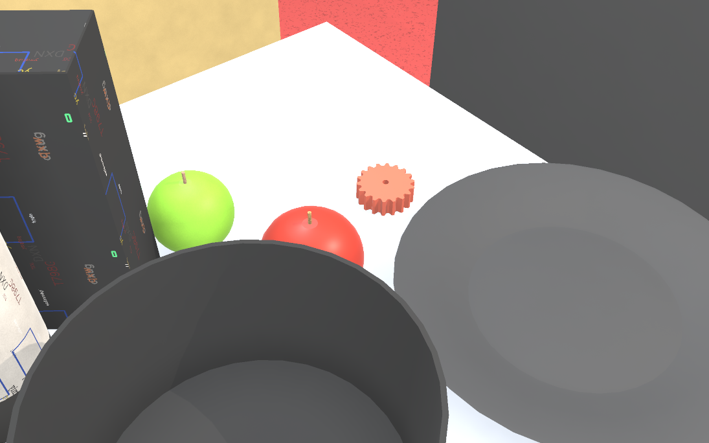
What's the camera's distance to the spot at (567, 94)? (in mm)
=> 832 mm
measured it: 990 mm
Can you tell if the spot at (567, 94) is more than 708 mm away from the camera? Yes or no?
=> Yes
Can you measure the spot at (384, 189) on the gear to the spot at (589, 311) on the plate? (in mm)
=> 221 mm
